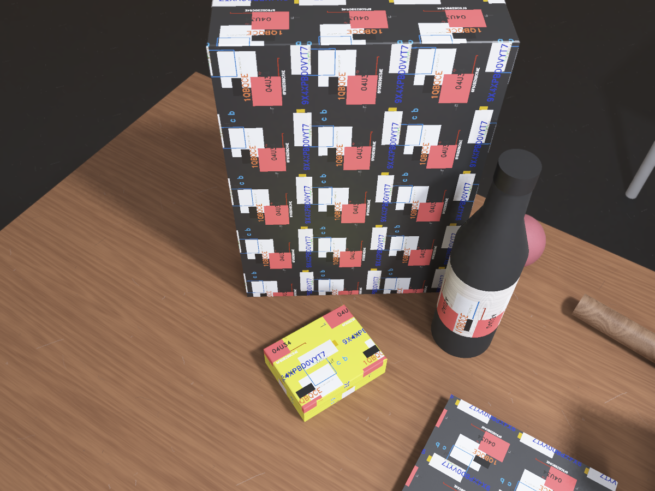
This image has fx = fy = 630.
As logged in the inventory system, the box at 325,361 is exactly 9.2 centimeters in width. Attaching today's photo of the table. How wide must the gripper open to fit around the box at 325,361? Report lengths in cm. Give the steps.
True size ≈ 9.2 cm (given)
No estimate is needed, so the answer is 9.2 cm.
